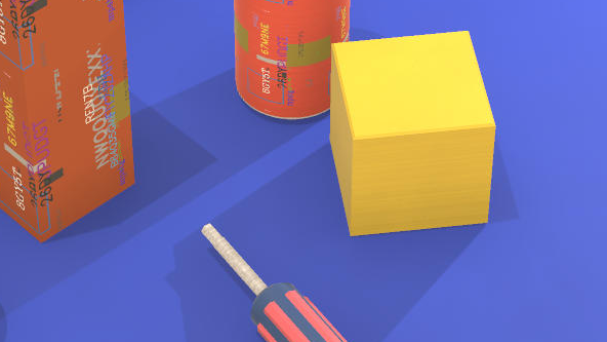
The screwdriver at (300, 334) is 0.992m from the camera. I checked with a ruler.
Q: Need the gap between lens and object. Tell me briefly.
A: It's 0.992m, as stated.
